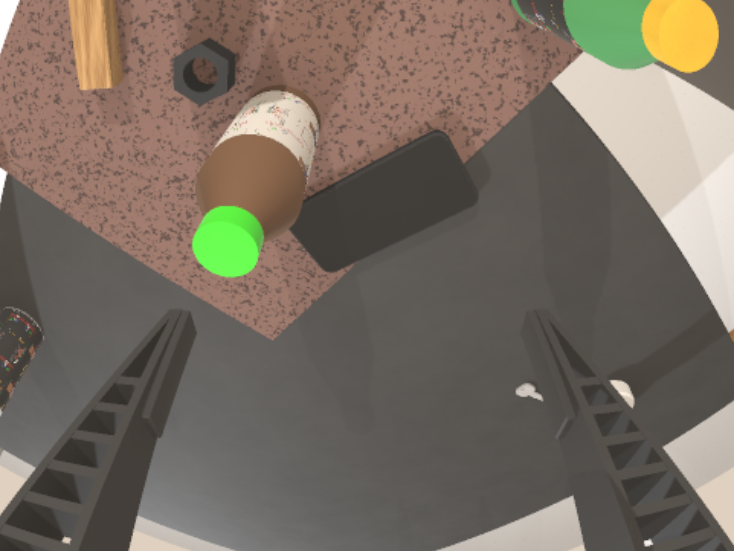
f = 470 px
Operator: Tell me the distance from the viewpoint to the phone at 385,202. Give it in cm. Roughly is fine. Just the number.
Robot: 35
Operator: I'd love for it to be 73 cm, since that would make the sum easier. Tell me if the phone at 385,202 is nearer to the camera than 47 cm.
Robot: yes
